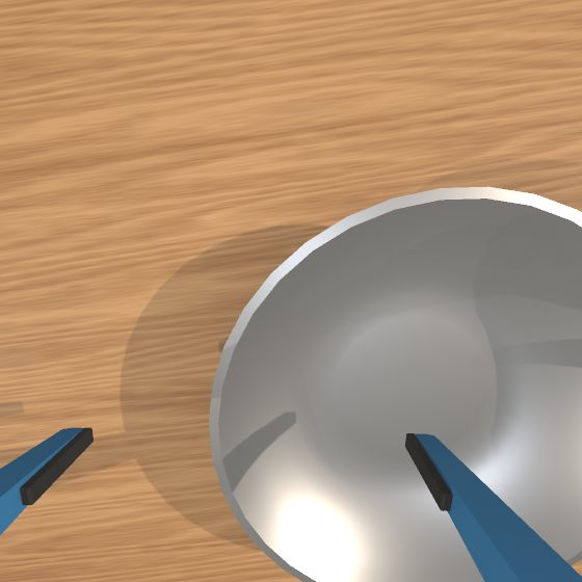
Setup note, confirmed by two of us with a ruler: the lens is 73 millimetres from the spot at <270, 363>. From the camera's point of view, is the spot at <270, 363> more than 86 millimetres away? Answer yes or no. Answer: no
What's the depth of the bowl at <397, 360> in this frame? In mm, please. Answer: 81 millimetres
